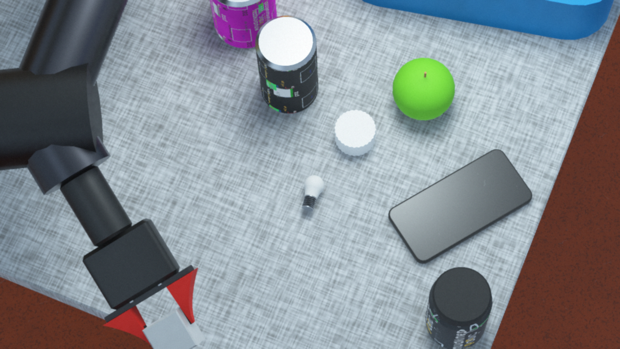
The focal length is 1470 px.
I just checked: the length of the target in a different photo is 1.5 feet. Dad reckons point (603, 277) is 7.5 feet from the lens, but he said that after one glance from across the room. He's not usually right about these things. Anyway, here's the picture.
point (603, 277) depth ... 8.4 feet
